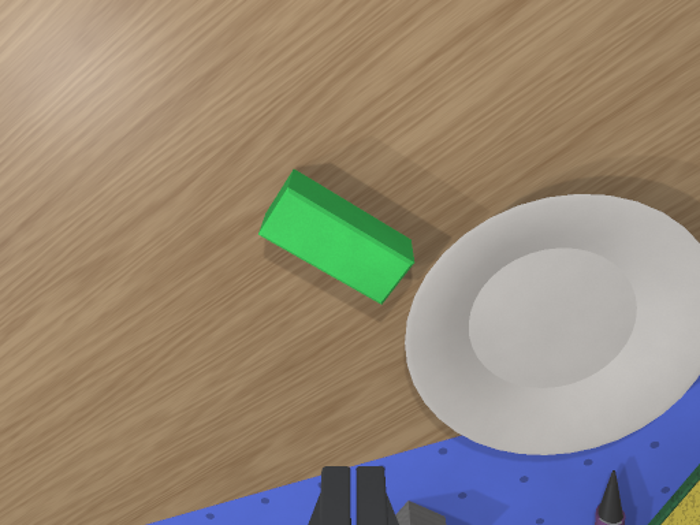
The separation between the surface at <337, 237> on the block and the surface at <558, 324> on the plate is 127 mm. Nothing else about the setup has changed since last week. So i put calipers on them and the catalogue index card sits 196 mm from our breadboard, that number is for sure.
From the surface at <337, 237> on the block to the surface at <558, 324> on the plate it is 127 mm.
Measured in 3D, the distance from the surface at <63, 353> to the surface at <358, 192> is 184 mm.
